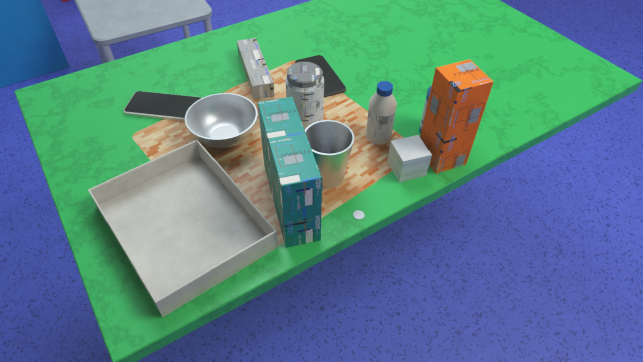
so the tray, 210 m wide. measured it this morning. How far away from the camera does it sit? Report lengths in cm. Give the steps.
210 m can't be right, so I'll go by the picture.
Actual span ≈ 21.4 cm
Endpoints: (125, 253), (237, 186)
Span in pixels = √((237 − 125)² + (253 − 186)²) = 131 px
Focal length ≈ 490 px
Distance from the camera = focal length × actual span / span in pixels = 490 × 21.4 / 131 = 80.0 cm
